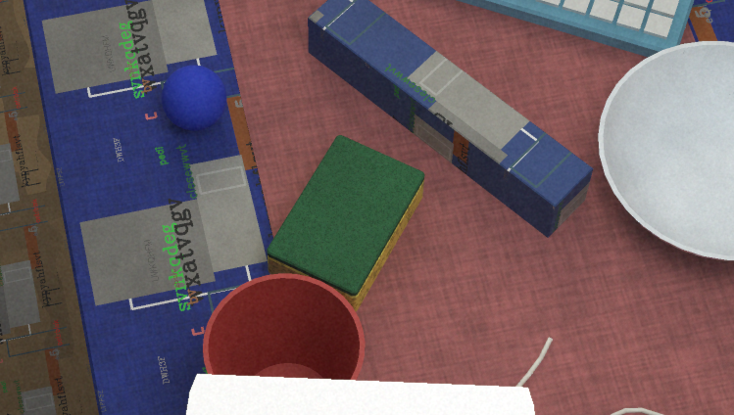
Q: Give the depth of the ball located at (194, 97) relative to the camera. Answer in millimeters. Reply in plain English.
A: The camera is separated from the ball located at (194, 97) by 1129 mm.
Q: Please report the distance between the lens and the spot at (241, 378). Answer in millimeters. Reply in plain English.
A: The depth of the spot at (241, 378) is 529 mm.
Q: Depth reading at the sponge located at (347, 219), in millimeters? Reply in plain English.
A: The camera is separated from the sponge located at (347, 219) by 1097 mm.
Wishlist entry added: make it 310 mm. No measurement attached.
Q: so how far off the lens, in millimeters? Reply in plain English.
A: Along the camera's viewing axis, the sponge located at (347, 219) is 1097 mm out.
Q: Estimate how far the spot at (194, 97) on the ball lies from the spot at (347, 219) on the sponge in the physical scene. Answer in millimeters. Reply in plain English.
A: The Euclidean distance from the spot at (347, 219) on the sponge to the spot at (194, 97) on the ball measures 130 mm.
